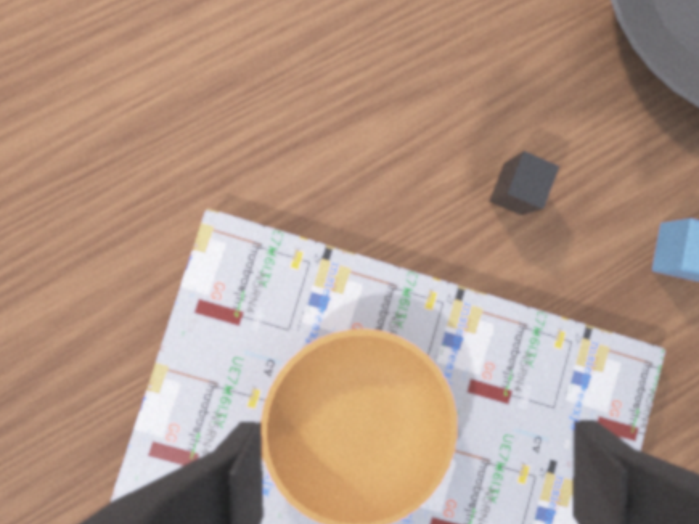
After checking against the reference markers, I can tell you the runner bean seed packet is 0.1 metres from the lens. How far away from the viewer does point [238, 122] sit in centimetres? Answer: 29.5 centimetres, roughly.
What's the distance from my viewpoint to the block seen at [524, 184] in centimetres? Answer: 27.5 centimetres.
